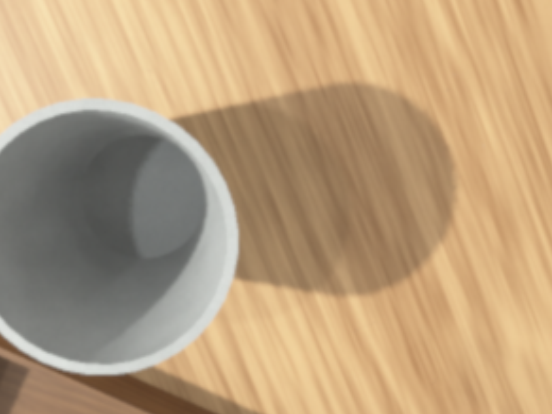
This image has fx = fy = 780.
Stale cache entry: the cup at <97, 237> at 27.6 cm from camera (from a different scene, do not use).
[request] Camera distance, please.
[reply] 30 cm
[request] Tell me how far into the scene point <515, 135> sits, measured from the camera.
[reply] 30.3 cm
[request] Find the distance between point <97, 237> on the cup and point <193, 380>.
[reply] 7 cm
